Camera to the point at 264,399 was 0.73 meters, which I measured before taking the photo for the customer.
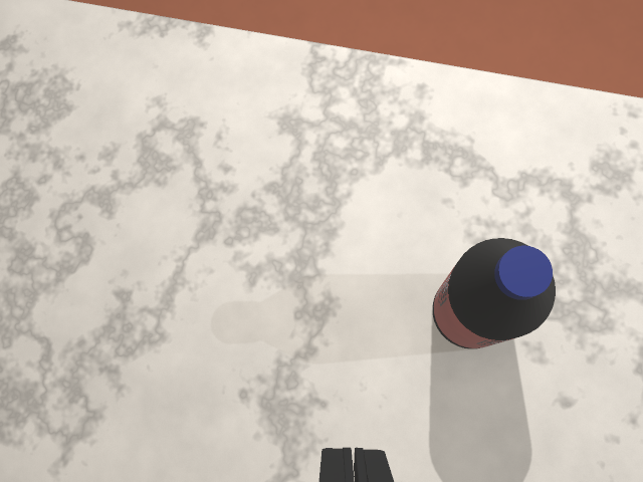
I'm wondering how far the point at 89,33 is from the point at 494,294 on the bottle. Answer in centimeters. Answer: 72.1 cm
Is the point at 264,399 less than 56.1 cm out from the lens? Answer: no
